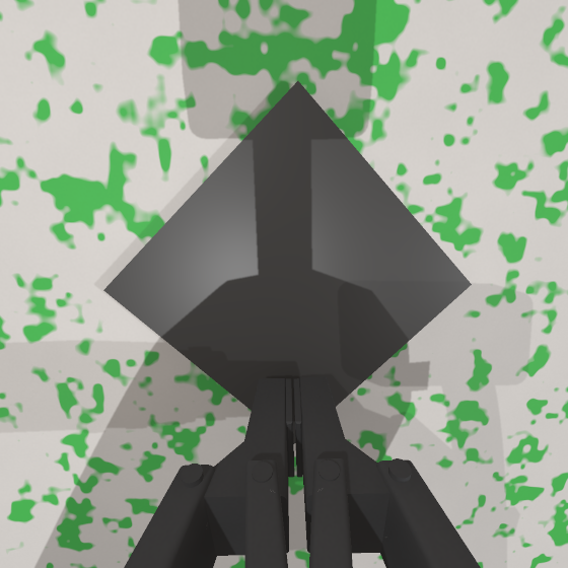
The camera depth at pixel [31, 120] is 3.5 in.
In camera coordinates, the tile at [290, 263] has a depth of 3.9 in.
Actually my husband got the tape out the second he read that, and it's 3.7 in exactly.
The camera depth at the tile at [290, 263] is 3.7 in.
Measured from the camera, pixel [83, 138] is 3.4 in away.
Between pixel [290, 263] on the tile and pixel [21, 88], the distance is 3.1 in.
